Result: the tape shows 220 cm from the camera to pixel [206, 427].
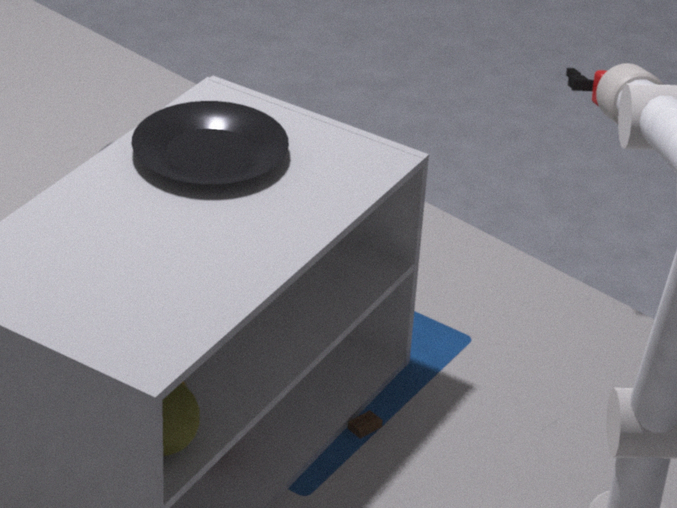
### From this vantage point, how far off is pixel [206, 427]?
220 cm

